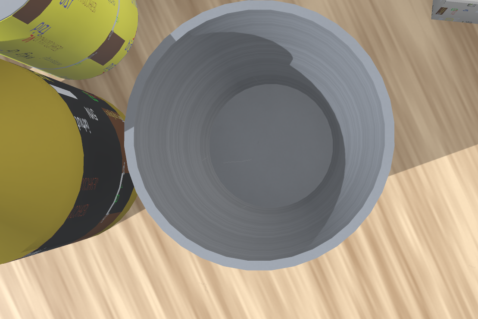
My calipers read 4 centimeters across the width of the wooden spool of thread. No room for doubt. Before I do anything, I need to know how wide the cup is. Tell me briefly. Somewhere near 8 centimeters.
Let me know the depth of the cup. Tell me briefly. Roughly 37 centimeters.
